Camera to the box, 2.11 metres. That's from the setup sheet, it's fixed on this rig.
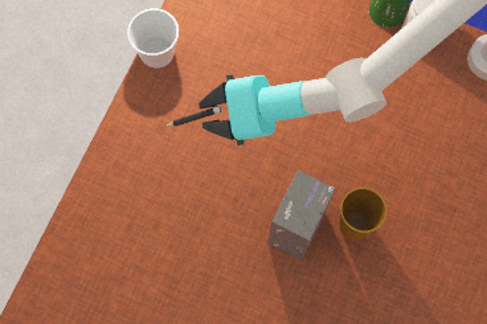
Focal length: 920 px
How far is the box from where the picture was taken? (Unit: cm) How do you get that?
Depth ≈ 211.0 cm (given)
So the depth is 211.0 cm.
